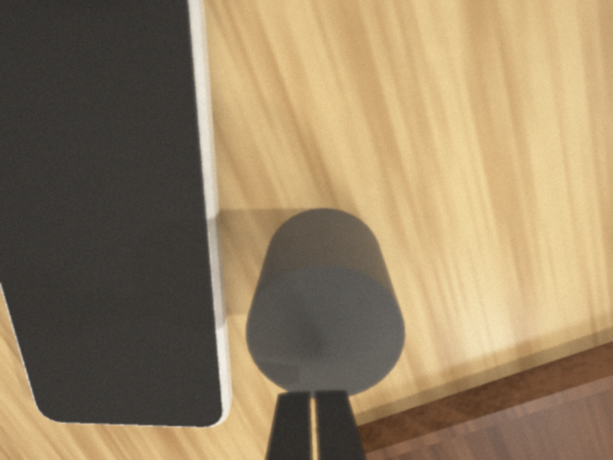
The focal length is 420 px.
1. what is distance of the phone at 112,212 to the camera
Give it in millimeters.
116 millimeters
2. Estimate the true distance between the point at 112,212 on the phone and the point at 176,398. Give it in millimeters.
67 millimeters
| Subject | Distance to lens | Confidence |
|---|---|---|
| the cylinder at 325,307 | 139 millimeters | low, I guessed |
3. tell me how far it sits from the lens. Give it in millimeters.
90 millimeters
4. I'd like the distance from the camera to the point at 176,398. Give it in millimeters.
139 millimeters
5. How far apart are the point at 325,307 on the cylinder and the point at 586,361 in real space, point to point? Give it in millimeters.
99 millimeters
